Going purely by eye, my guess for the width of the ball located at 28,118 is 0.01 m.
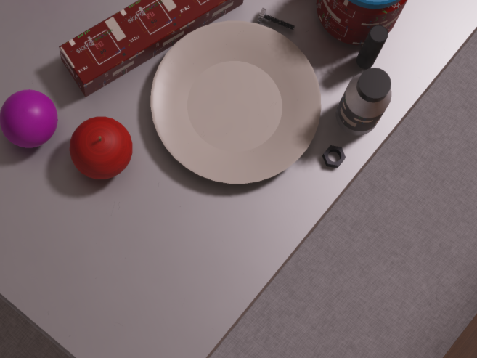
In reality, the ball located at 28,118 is 0.06 m wide.
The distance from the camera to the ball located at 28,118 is 1.22 m.
